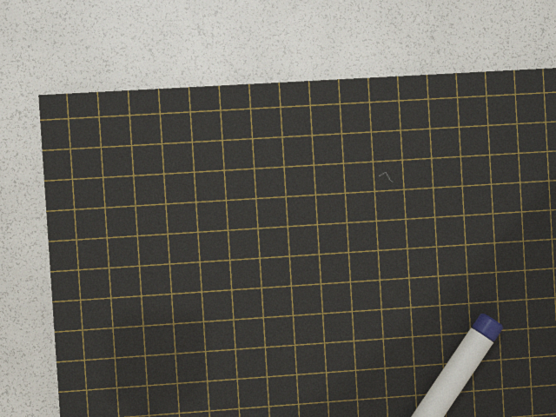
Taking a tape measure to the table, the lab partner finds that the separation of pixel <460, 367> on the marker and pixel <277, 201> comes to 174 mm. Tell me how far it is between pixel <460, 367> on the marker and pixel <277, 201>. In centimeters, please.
17.4 cm
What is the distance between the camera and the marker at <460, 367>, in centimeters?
34.8 cm
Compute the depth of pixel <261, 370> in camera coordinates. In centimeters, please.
35.9 cm
